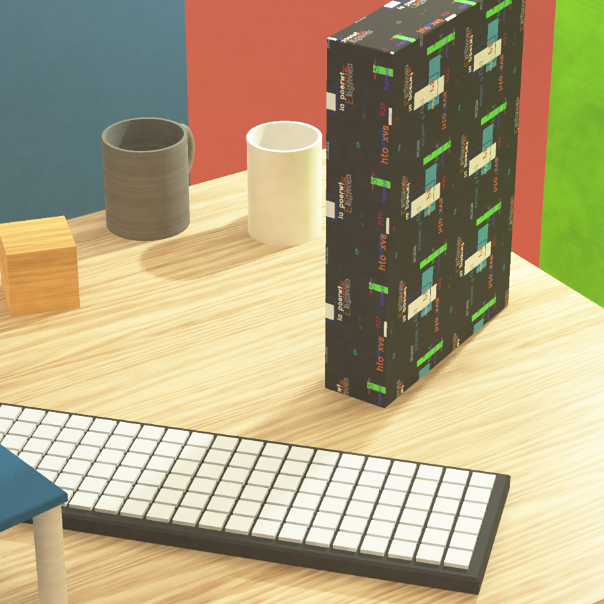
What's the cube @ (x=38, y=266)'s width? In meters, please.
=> 0.06 meters
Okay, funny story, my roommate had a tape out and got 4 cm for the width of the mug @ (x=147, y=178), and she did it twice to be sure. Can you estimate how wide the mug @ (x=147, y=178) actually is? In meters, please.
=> 0.04 meters
